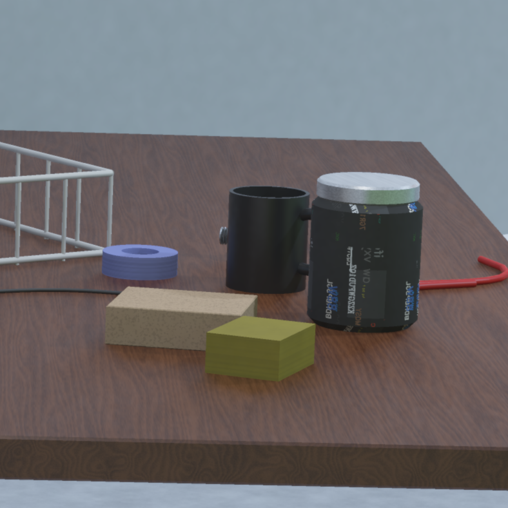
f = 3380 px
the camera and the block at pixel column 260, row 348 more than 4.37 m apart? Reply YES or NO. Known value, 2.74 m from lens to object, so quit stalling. NO.
